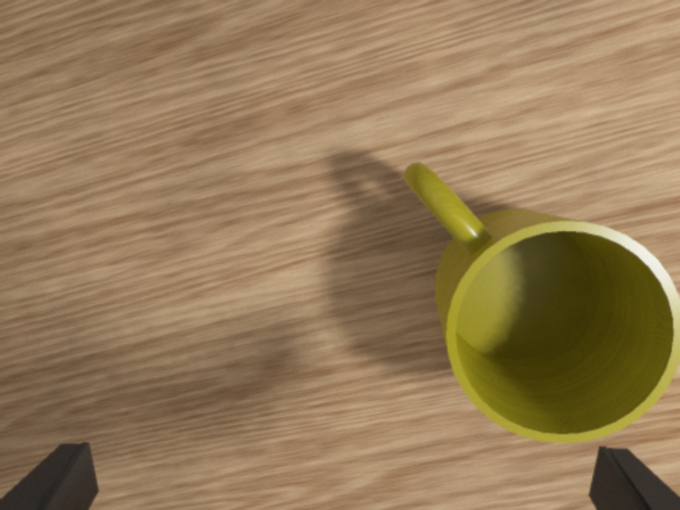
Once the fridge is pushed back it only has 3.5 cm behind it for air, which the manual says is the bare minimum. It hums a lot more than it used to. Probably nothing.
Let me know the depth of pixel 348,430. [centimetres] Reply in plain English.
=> That's 26.9 centimetres.
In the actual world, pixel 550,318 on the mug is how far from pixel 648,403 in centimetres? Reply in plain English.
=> Around 7.7 centimetres, point to point.
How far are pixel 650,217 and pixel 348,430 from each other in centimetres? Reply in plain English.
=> Around 16.9 centimetres, point to point.
